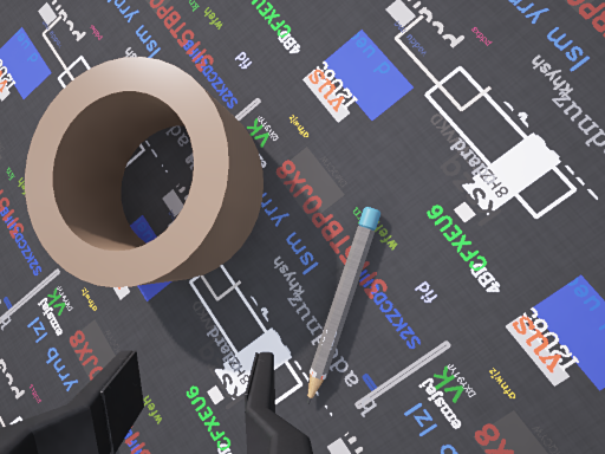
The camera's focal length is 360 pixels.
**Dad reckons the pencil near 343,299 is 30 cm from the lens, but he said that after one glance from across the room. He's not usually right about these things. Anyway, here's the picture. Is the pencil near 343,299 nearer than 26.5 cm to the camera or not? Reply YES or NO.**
YES

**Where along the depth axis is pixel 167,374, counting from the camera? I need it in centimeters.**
21 cm

